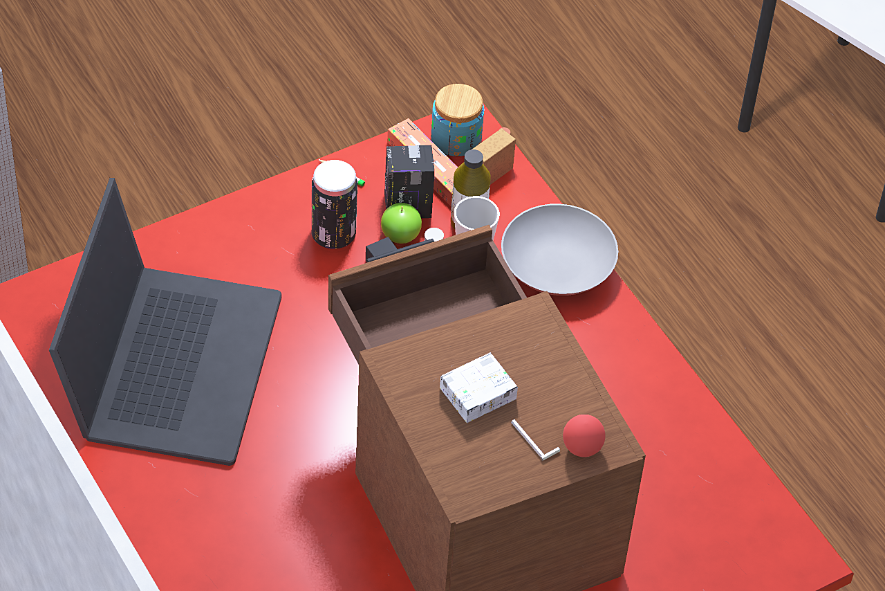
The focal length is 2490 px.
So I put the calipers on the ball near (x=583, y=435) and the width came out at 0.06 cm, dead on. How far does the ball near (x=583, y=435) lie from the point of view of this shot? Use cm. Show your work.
0.06 cm can't be right, so I'll go by the picture.
Real span ≈ 5.8 cm
Opposite edges: (569, 421), (599, 450)
Apparent span = √((599 − 569)² + (450 − 421)²) = 42 px
Depth = focal length × real span / apparent span = 2490 × 5.8 / 42 = 343.9 cm
